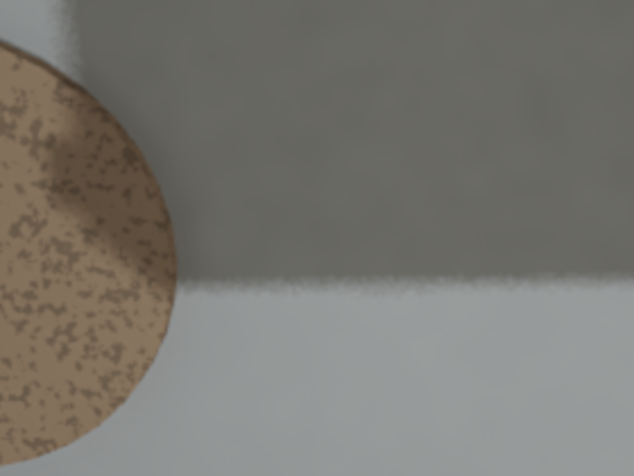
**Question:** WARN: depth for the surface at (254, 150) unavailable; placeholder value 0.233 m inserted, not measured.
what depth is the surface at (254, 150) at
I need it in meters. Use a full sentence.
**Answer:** The distance between the lens and the surface at (254, 150) is 0.19 m.

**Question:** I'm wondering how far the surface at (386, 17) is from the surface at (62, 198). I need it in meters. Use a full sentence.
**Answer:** Measured point to point, the surface at (62, 198) and the surface at (386, 17) are 0.073 m apart.

